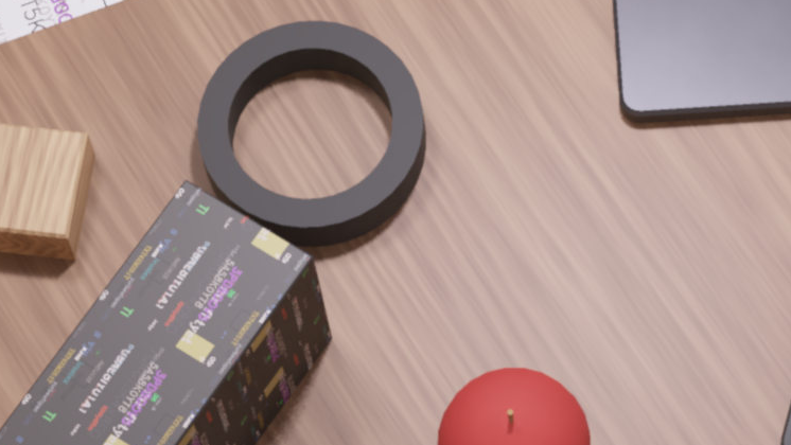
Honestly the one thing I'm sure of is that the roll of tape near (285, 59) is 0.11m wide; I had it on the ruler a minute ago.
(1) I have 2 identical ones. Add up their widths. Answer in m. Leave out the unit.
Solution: 0.22
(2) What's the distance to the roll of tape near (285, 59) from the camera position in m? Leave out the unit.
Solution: 1.92
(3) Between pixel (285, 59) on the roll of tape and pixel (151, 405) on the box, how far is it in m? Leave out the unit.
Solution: 0.23
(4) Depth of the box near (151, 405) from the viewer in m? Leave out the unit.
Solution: 1.76
